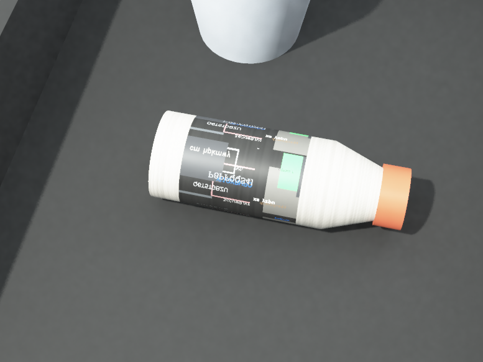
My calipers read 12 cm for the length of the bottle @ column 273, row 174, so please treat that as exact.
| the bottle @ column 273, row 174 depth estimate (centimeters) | 40.8 |
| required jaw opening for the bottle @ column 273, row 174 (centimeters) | 4.2 |
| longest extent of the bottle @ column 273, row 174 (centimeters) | 12 |
